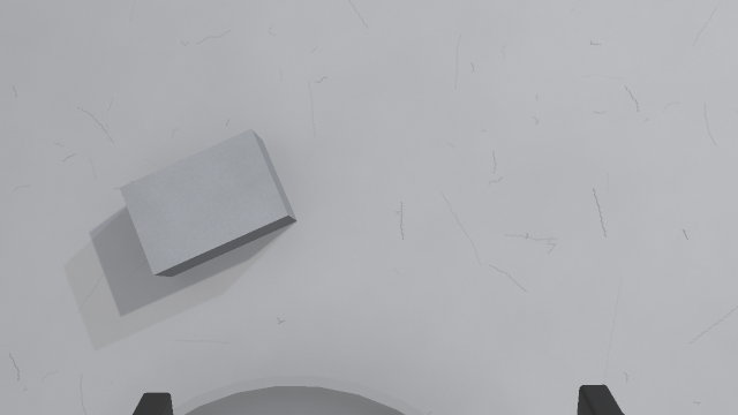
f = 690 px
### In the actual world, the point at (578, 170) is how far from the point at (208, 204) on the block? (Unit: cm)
13.2

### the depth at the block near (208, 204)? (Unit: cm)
23.6

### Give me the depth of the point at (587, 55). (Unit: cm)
25.2

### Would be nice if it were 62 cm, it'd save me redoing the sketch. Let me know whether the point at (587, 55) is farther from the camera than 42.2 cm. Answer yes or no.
No.

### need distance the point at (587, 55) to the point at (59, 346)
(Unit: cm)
22.1

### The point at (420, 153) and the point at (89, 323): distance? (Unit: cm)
13.6

